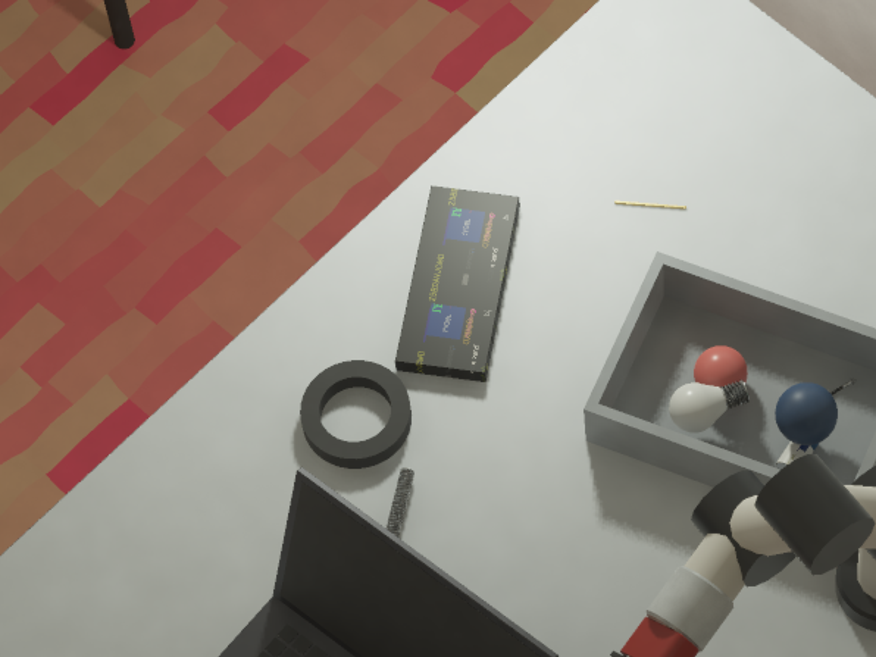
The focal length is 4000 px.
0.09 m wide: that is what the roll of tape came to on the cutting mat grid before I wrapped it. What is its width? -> 0.09 m
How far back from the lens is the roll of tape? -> 3.24 m
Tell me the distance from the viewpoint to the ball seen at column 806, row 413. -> 3.19 m
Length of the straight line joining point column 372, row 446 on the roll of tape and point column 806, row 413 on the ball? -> 0.35 m
